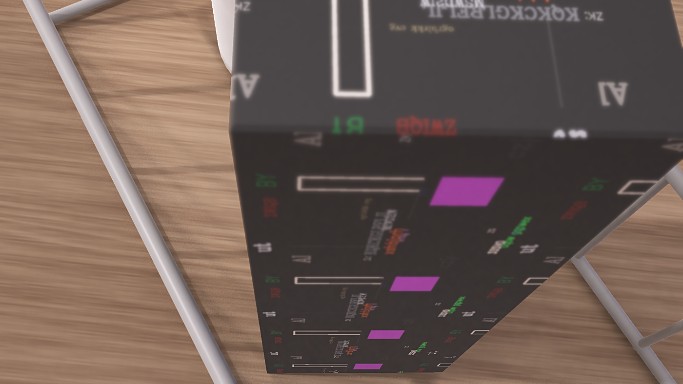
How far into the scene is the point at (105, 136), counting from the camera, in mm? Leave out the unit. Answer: 234
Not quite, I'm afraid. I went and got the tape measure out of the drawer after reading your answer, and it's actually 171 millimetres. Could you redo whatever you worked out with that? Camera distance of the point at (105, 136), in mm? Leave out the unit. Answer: 171
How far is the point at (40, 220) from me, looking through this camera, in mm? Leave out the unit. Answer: 235
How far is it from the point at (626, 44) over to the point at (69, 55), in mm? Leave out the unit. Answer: 140
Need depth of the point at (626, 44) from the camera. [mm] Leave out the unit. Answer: 86
